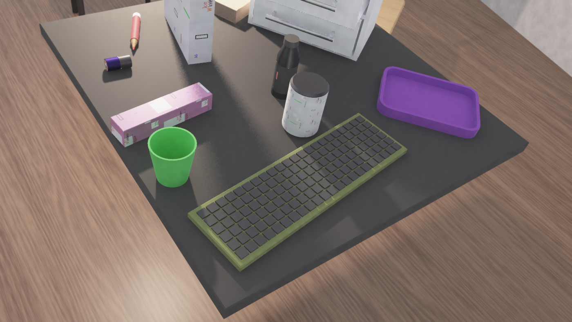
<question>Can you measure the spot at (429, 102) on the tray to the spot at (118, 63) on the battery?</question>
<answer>roughly 67.3 centimetres</answer>
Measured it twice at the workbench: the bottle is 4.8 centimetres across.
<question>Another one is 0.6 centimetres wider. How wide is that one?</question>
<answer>That would be 5.4 centimetres.</answer>
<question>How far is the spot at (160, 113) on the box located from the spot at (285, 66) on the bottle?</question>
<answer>28.7 centimetres</answer>
